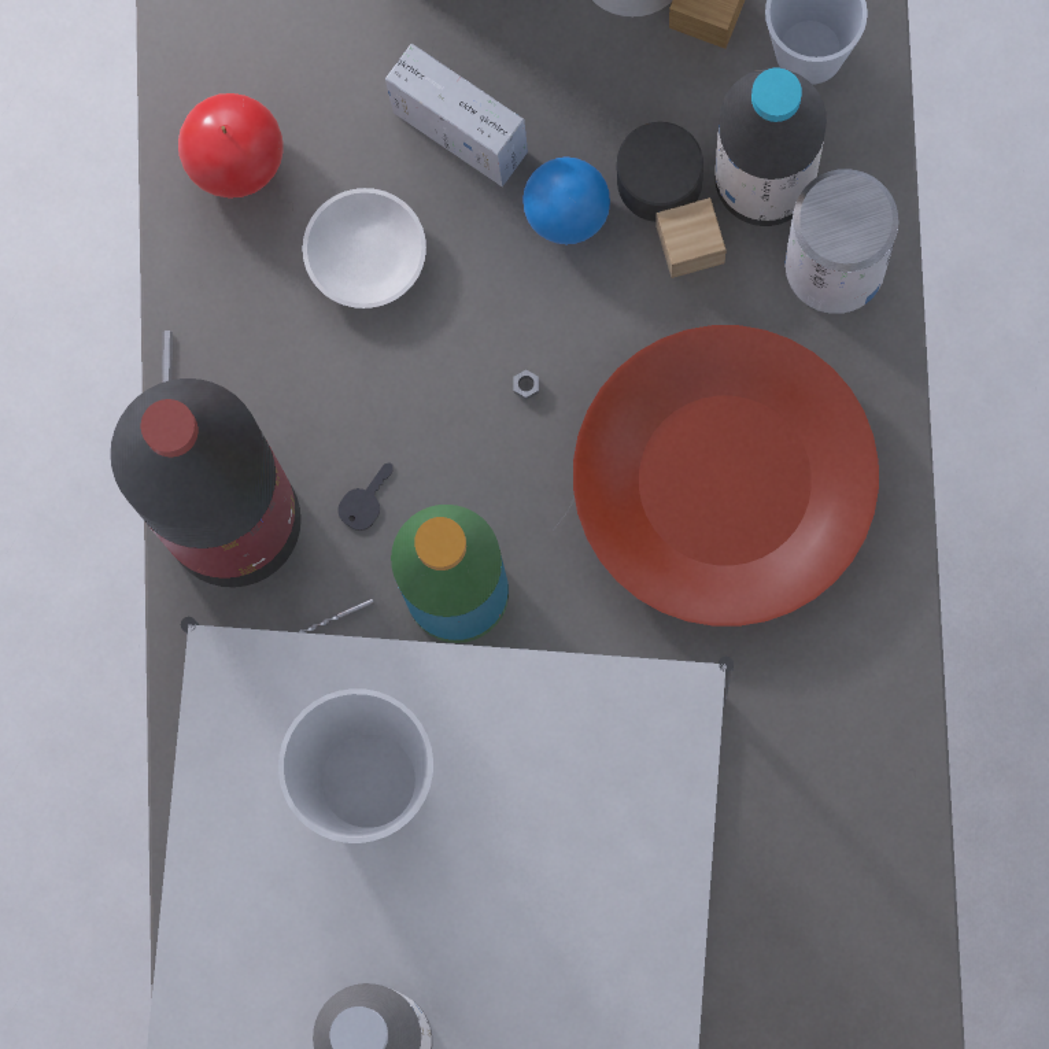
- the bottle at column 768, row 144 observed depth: 2.08m.
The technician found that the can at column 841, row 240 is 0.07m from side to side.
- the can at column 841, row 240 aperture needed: 0.07m.
